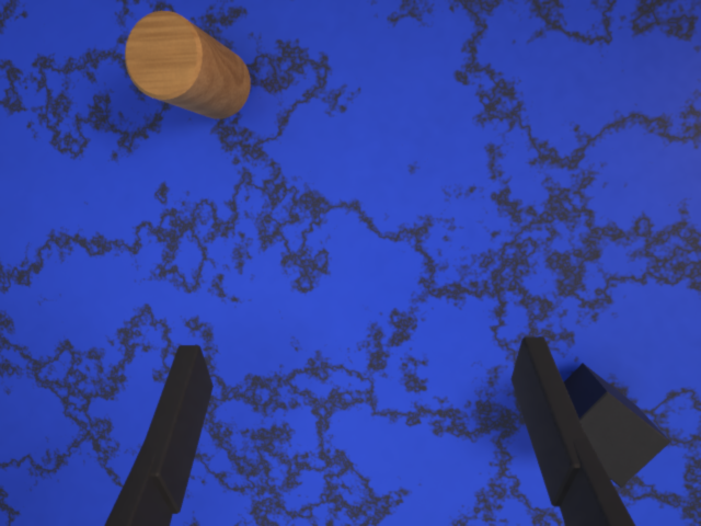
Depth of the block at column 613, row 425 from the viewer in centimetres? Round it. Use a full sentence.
The block at column 613, row 425 sits 19 cm from the camera.
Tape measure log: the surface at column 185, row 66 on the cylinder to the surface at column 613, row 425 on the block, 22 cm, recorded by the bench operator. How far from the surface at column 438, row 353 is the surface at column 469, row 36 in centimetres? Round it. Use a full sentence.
The 3D distance between the surface at column 469, row 36 and the surface at column 438, row 353 comes to 15 cm.
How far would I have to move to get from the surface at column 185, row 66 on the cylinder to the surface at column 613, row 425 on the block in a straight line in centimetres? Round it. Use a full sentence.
The segment joining the surface at column 185, row 66 on the cylinder and the surface at column 613, row 425 on the block has a length of 22 cm.
